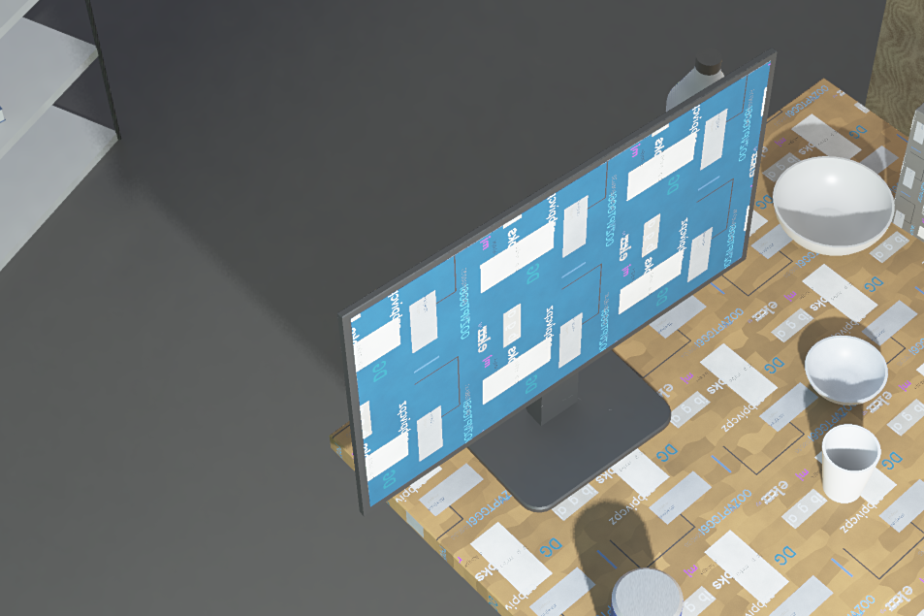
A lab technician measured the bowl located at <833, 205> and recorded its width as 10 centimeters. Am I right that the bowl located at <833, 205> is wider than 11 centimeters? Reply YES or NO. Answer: NO.
